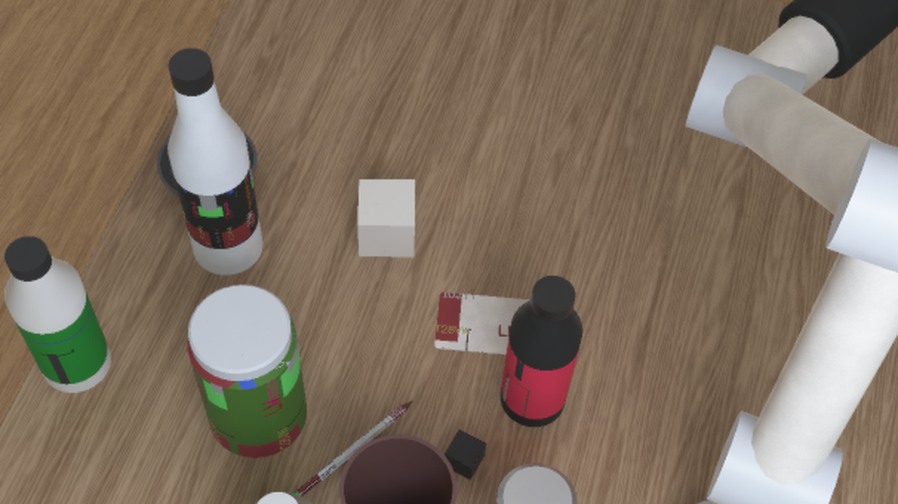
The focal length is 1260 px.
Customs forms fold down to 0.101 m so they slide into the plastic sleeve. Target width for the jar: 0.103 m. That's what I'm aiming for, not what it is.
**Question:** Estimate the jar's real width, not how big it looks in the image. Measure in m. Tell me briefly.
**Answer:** Roughly 0.074 metres.

